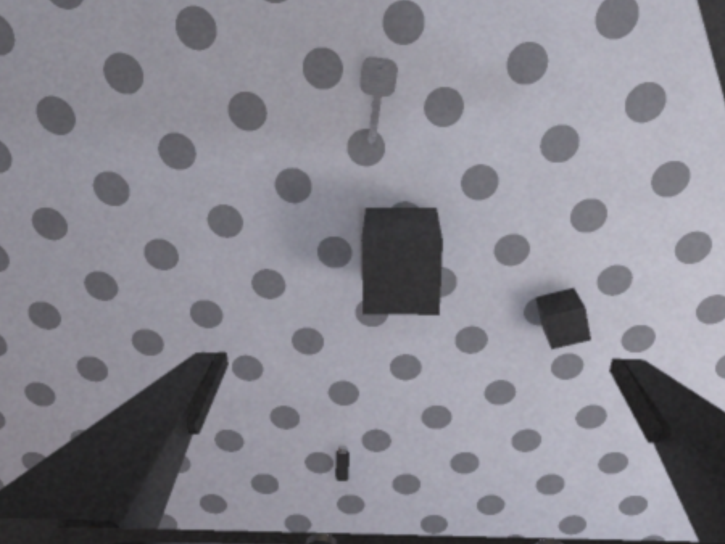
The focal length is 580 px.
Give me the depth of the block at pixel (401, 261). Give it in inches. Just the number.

14.5

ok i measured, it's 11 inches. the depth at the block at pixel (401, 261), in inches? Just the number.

11

